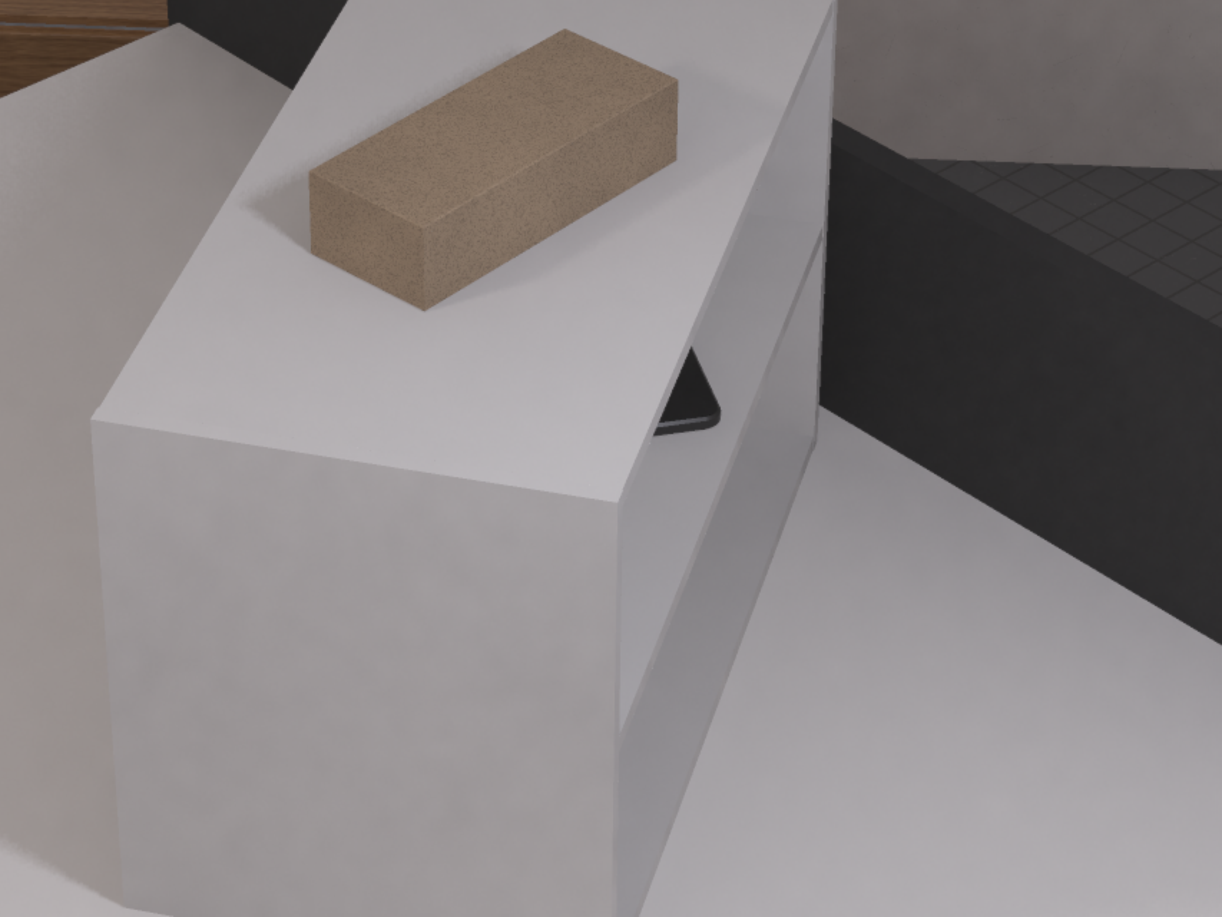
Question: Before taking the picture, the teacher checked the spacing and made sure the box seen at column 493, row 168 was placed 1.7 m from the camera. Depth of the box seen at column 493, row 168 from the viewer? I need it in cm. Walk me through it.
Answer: Depth ≈ 170.0 cm (your figure)
So the depth is 170.0 cm.
